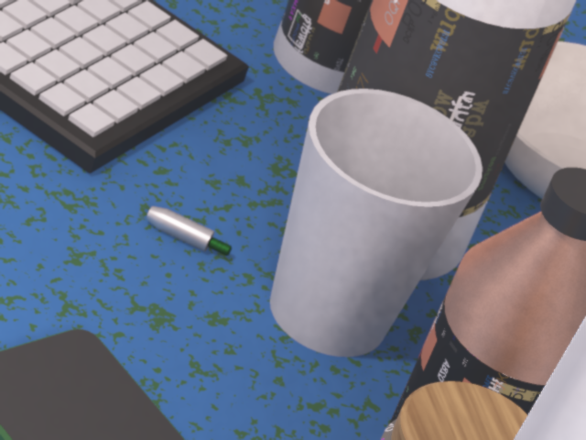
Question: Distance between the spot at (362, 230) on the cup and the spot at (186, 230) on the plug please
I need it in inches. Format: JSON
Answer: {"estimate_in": 4.5}

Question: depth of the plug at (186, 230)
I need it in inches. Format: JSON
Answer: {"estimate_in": 46.7}

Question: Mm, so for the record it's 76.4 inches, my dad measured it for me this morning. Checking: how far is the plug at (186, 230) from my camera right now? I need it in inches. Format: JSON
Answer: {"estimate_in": 76.4}

